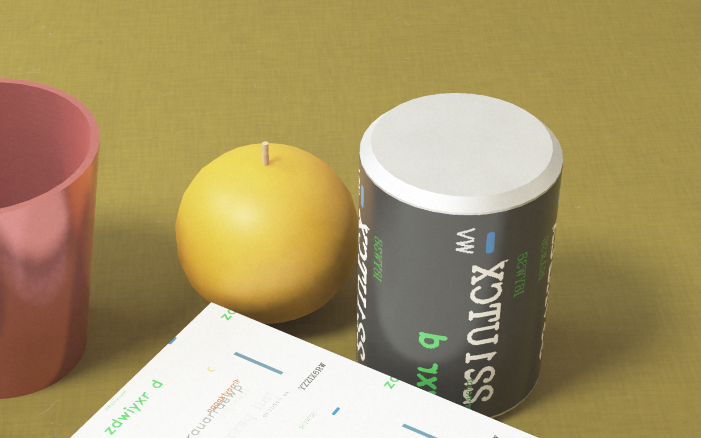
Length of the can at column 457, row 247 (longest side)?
114 mm
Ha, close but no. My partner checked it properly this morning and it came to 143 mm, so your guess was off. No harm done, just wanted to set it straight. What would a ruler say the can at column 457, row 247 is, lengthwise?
143 mm
